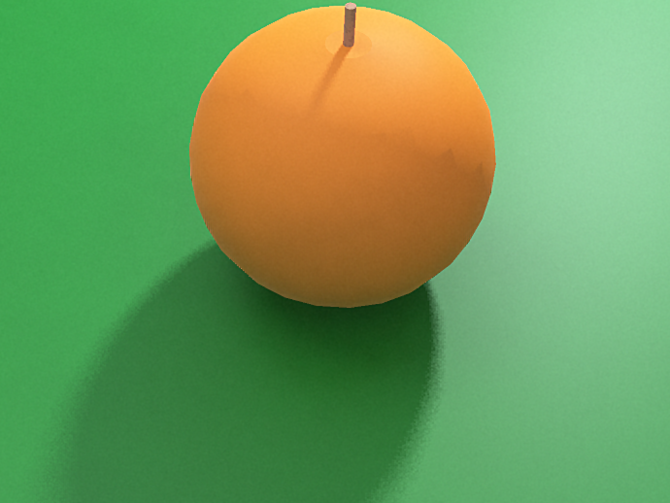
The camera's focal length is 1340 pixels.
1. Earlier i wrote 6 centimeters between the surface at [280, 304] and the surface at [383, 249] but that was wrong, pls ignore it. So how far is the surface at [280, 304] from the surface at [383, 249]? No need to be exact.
5 centimeters
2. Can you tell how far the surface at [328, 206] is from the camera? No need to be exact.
29 centimeters
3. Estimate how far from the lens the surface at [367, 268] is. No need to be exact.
30 centimeters
